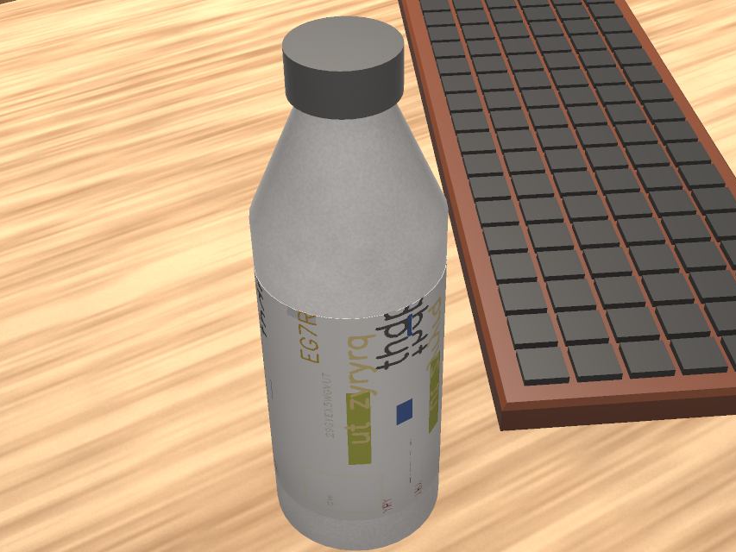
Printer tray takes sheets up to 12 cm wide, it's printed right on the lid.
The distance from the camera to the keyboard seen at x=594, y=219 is 46.1 cm.
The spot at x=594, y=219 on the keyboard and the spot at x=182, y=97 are 24 cm apart.
